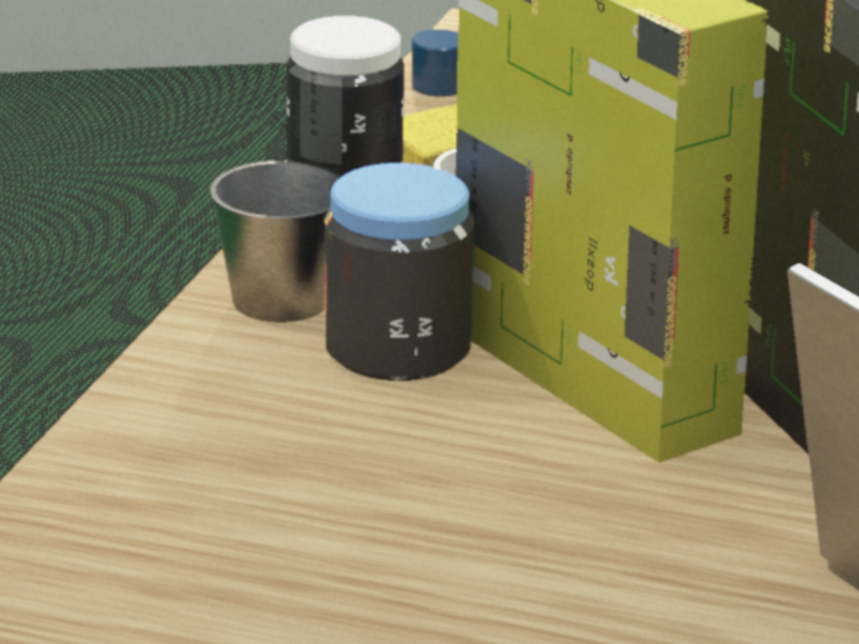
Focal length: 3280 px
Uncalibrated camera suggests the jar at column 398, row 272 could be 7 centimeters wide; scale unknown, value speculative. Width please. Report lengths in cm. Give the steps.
Distance: about 196.6 cm
Edges: (325, 272), (472, 272)
Span in the image = 472 - 325 = 147 px
True span = distance * span in the image / focal length = 196.6 * 147 / 3280 = 8.8 cm
